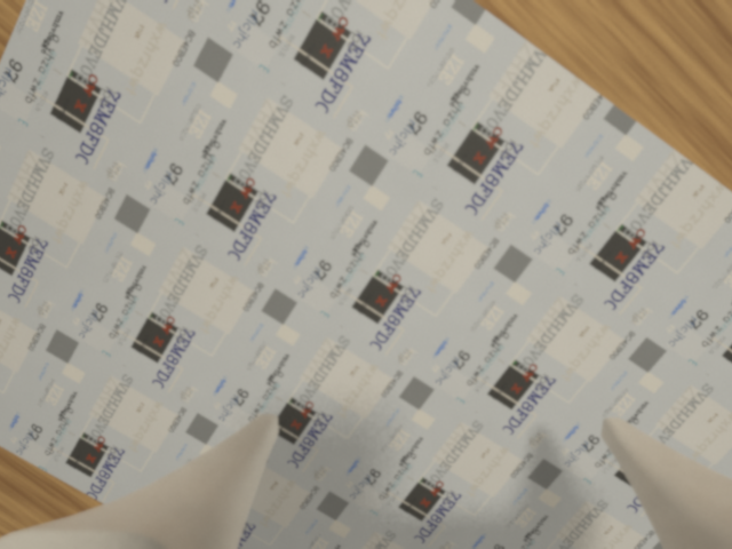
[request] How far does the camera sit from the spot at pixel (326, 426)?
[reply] Approximately 17 centimeters.
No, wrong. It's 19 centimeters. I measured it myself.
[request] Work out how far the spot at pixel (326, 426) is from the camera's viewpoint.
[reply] 19 centimeters.
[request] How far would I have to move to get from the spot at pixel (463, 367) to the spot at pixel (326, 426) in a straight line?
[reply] Approximately 6 centimeters.
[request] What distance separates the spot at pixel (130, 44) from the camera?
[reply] Approximately 17 centimeters.
